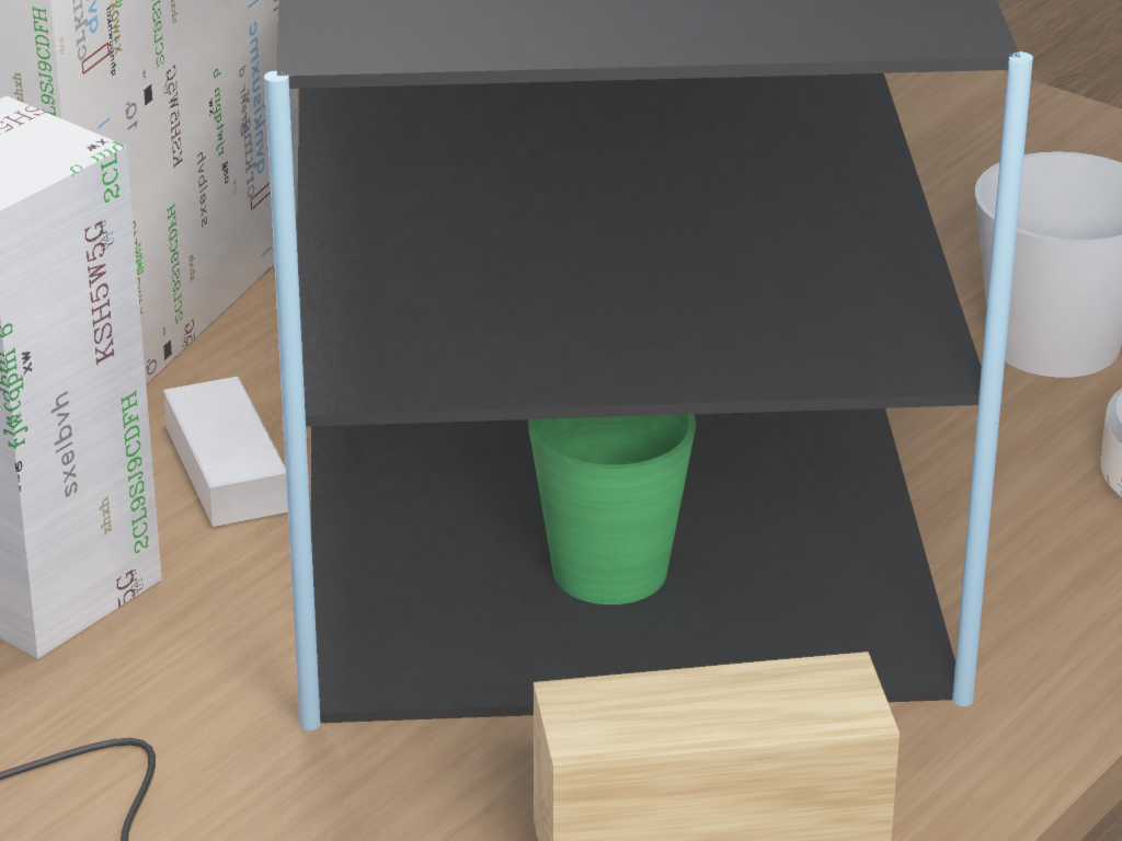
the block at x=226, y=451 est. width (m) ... 0.04
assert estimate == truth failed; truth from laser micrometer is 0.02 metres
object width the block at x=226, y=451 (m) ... 0.02
